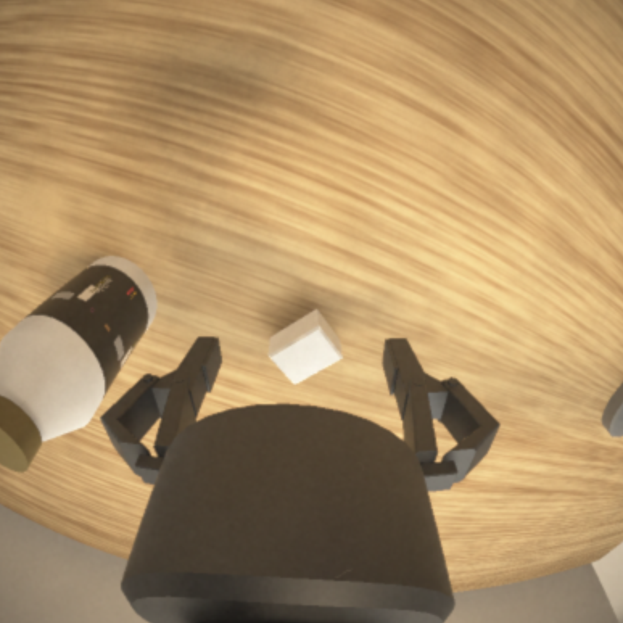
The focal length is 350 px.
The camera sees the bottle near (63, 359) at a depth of 4.6 inches.
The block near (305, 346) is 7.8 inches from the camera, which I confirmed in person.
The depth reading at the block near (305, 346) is 7.8 inches.
